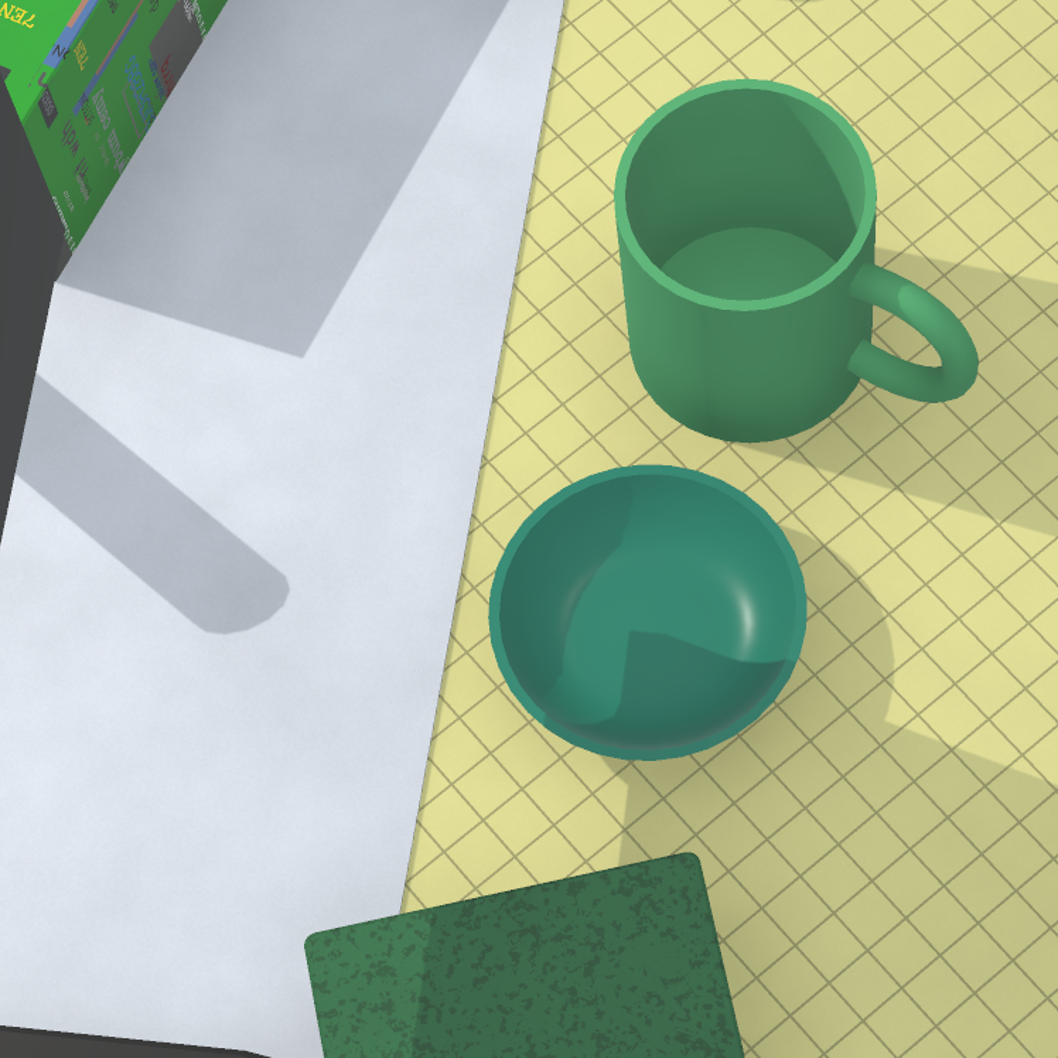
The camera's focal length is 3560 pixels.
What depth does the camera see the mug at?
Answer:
1028 millimeters.
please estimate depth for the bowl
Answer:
982 millimeters.
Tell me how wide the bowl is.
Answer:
86 millimeters.
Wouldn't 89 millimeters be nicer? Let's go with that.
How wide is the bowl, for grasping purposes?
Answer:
86 millimeters.
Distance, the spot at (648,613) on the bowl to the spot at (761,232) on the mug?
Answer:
122 millimeters.
